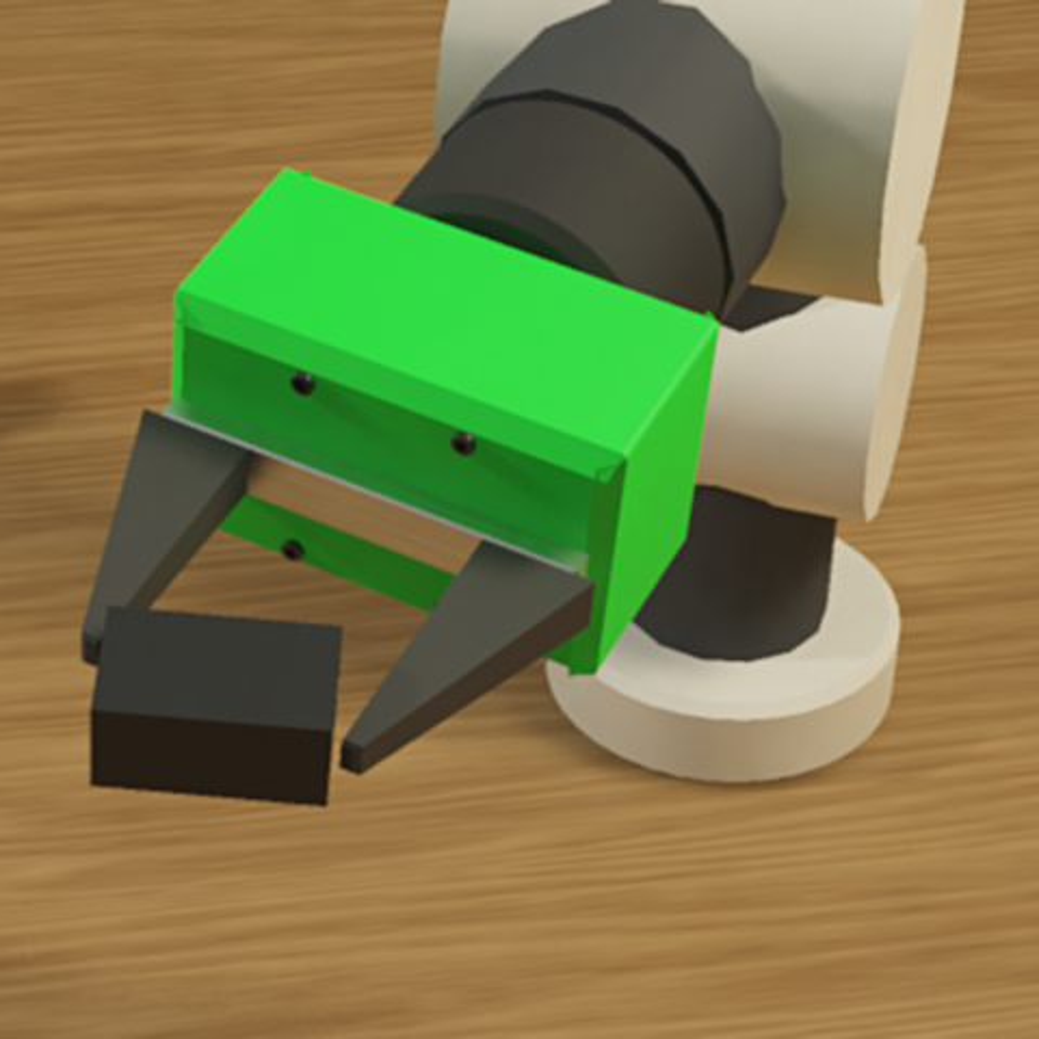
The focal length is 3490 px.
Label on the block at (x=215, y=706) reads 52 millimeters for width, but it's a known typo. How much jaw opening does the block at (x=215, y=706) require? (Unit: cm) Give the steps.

Distance from the camera ≈ 62.0 cm
Edges: (94, 695), (333, 716)
Span in the image = sqrt((333 - 94)^2 + (716 - 695)^2) = 240 px
Physical span = distance from the camera * span in the image / focal length = 62.0 * 240 / 3490 = 4.3 cm
